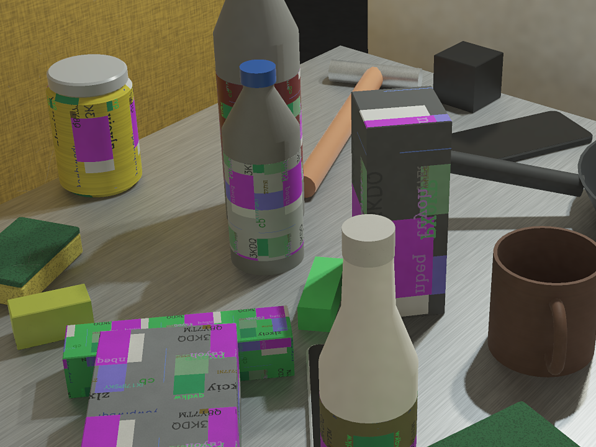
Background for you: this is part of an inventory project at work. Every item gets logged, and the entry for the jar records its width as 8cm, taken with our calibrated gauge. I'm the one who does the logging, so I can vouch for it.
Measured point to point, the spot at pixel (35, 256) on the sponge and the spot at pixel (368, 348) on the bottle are 44.7cm apart.
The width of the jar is 8cm.
